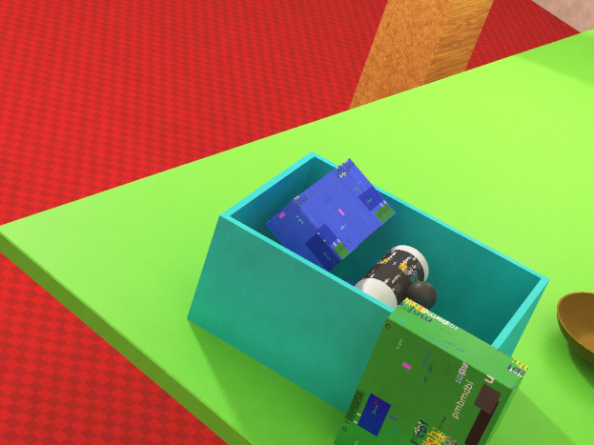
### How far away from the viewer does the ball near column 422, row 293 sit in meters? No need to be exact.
1.6 meters

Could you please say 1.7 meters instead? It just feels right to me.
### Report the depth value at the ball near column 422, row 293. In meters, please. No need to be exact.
1.6 meters

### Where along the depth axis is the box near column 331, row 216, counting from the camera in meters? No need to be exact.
1.6 meters

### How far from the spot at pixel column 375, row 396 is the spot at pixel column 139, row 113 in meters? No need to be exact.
2.4 meters

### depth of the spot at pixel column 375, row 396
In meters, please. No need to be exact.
1.5 meters

